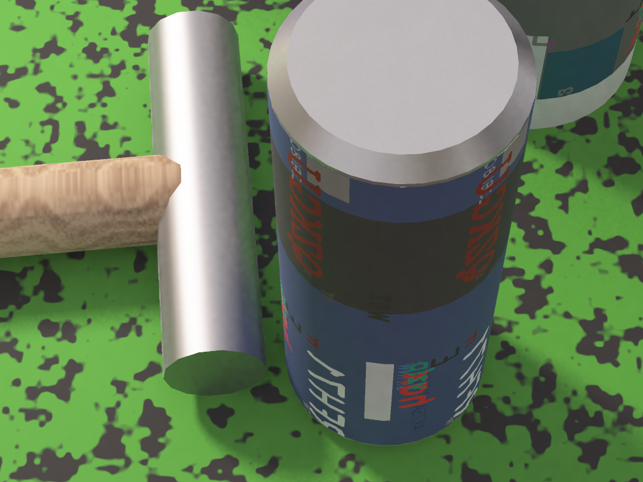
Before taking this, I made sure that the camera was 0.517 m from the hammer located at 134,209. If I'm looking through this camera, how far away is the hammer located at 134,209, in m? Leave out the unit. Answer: 0.517
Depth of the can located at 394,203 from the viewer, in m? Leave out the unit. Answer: 0.366
